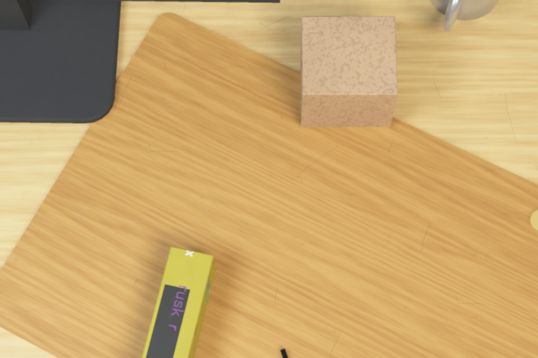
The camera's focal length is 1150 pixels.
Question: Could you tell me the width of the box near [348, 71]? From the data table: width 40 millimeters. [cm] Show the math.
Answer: Actual size ≈ 4.0 cm (from the question)
So the width is 4.0 cm.
